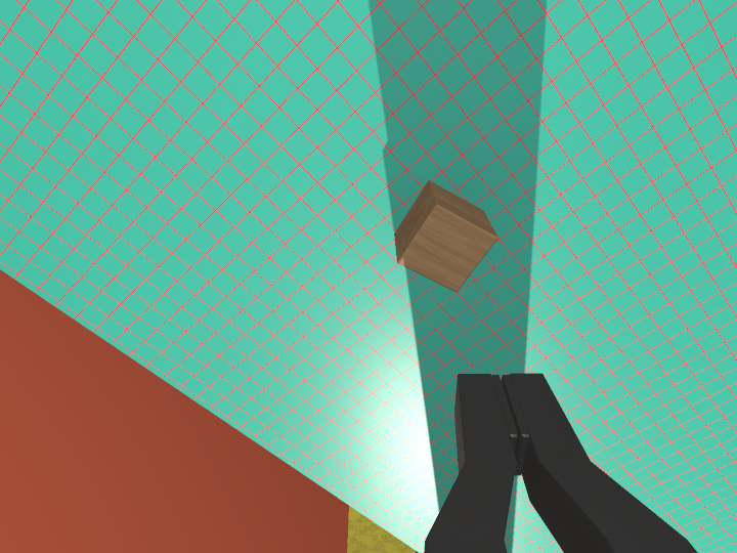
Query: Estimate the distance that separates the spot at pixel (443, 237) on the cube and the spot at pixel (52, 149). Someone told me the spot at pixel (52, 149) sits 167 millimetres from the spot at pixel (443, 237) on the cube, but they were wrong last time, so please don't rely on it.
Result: Approximately 154 millimetres.
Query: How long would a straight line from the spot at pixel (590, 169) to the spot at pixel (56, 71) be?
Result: Approximately 202 millimetres.
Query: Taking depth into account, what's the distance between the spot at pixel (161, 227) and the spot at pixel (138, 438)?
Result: Approximately 508 millimetres.
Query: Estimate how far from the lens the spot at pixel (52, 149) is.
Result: Approximately 184 millimetres.
